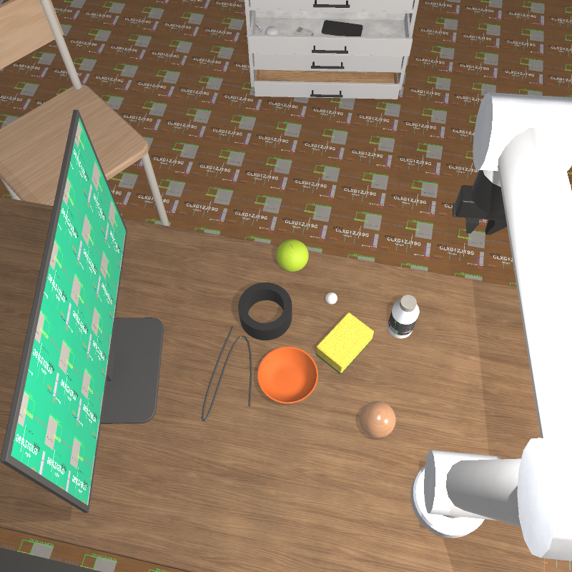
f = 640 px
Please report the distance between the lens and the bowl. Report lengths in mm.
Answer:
1245
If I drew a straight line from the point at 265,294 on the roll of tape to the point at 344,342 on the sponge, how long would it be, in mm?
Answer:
194
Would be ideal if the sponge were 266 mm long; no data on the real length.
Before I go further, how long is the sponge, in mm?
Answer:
109
